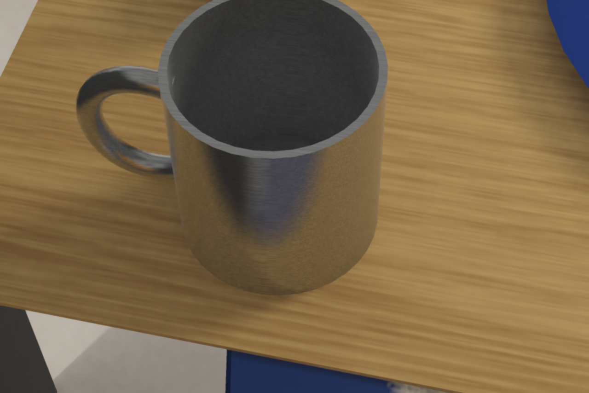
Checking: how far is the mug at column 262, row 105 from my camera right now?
484 mm
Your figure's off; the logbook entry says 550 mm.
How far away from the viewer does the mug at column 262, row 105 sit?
550 mm
